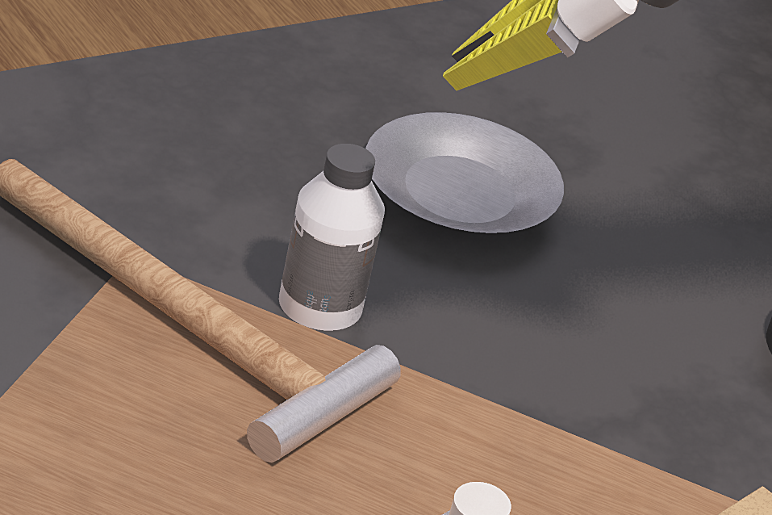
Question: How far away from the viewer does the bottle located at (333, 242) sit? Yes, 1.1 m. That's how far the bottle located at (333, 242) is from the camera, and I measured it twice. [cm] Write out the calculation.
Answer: Depth = 110.0 cm (your figure)
So the depth is 110.0 cm.
